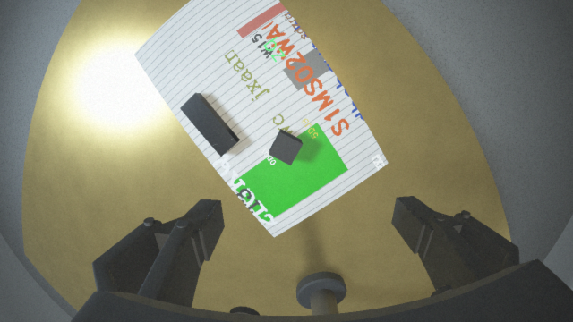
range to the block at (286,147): 0.26 m.
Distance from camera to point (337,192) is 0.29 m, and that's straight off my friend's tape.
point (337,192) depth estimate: 0.29 m.
